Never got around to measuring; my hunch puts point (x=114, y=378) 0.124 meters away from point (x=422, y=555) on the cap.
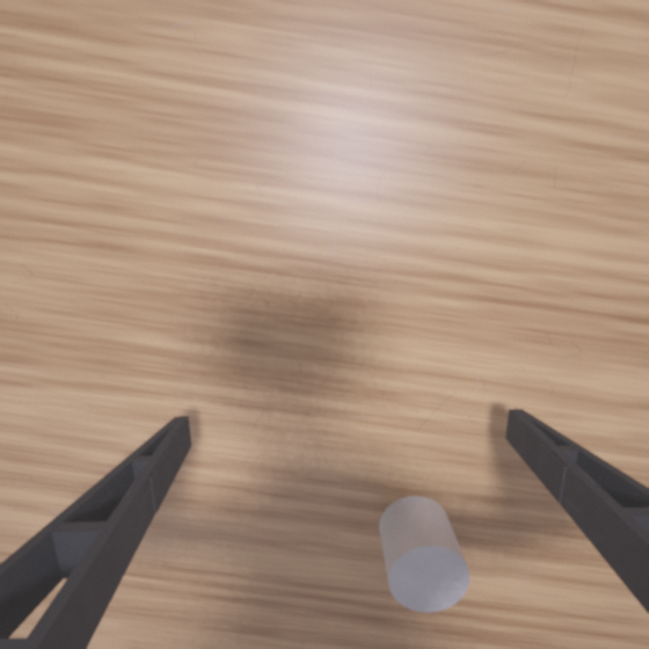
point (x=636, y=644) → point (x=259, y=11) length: 0.292 meters.
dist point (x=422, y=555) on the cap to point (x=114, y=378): 0.127 meters.
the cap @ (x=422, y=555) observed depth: 0.14 meters.
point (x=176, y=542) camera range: 0.171 meters.
